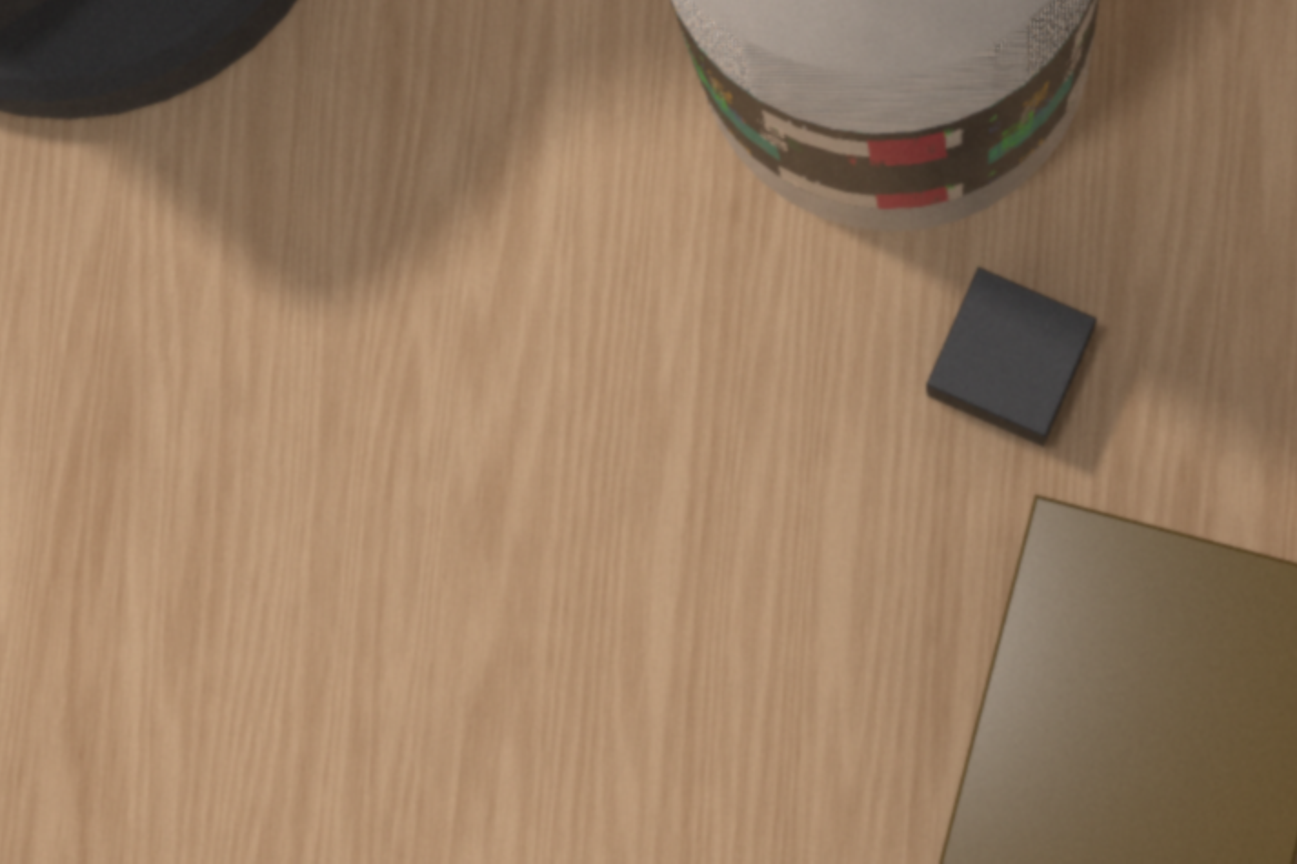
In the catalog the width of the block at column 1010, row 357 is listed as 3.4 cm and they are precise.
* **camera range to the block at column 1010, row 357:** 130.3 cm.
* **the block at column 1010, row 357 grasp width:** 3.4 cm.
